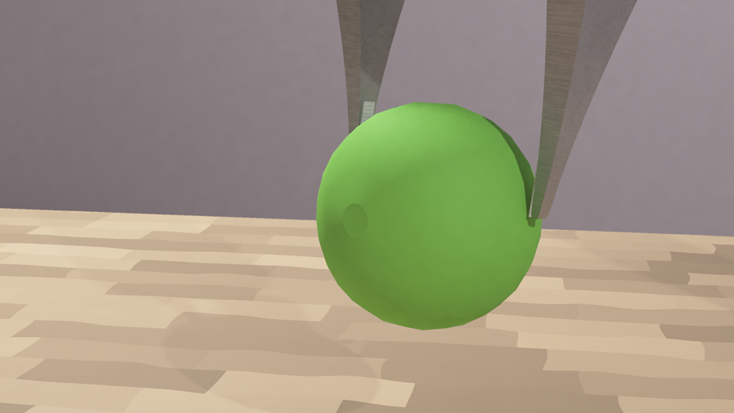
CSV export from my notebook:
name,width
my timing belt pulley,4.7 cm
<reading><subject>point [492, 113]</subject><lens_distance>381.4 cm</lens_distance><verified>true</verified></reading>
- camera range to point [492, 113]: 381.4 cm
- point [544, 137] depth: 41.8 cm
